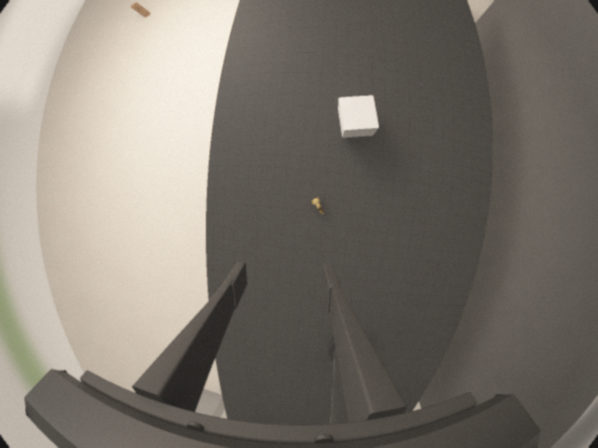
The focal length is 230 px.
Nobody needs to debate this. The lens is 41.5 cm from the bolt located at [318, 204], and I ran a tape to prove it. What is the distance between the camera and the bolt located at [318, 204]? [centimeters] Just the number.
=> 41.5
